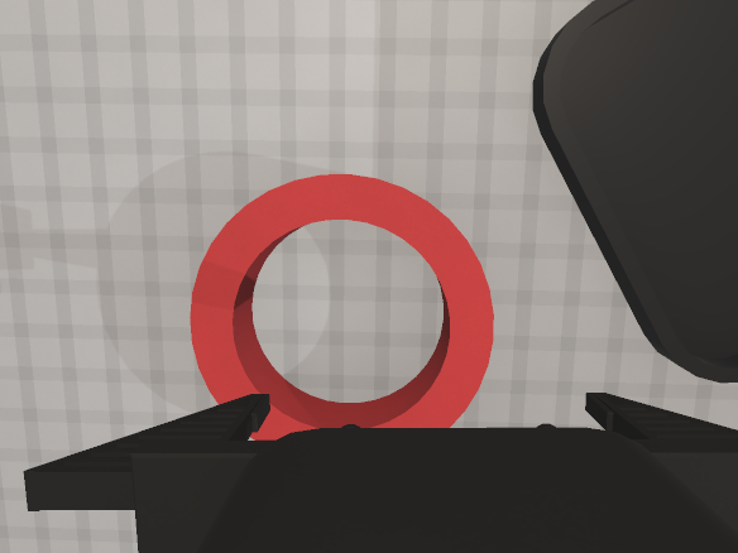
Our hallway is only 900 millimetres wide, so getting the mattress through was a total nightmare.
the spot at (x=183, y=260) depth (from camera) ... 196 millimetres
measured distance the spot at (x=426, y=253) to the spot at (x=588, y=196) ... 61 millimetres
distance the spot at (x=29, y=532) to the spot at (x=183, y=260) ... 142 millimetres
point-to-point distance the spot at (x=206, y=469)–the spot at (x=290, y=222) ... 95 millimetres
